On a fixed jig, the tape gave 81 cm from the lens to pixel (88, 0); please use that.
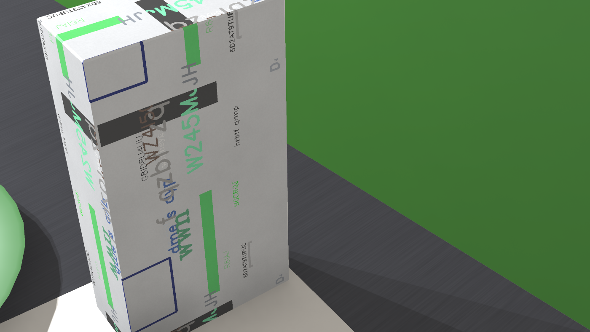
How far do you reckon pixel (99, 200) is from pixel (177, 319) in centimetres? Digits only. 7.6
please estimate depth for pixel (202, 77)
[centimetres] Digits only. 31.5
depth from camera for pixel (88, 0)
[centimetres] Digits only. 81
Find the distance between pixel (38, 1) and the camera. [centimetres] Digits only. 64.6
